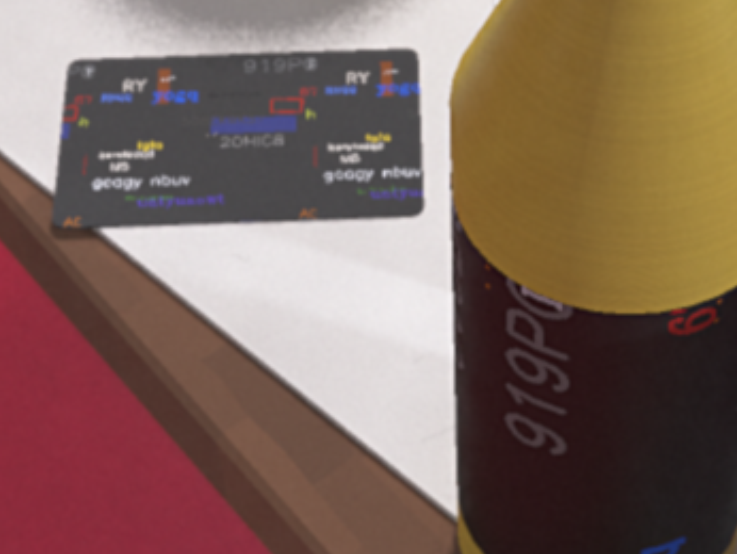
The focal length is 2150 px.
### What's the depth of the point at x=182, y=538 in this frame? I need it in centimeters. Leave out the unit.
146.2

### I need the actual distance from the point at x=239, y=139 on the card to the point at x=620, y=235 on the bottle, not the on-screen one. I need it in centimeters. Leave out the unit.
20.1

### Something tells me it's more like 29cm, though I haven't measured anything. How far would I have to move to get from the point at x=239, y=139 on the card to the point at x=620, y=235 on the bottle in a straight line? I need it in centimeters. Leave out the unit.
20.1

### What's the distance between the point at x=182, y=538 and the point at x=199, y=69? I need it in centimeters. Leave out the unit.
96.5

